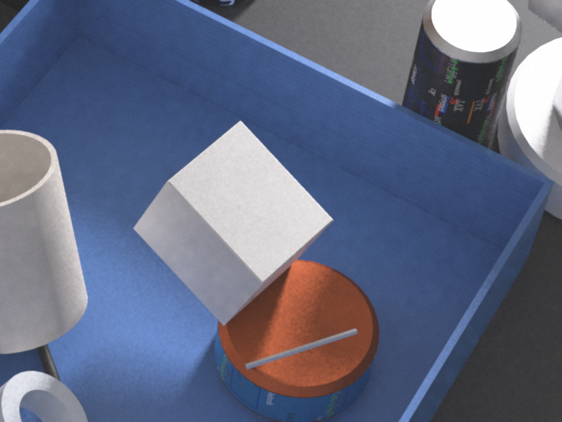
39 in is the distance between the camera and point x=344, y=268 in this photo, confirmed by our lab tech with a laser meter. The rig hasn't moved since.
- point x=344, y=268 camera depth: 39 in.
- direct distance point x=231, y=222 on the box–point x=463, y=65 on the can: 5.4 in.
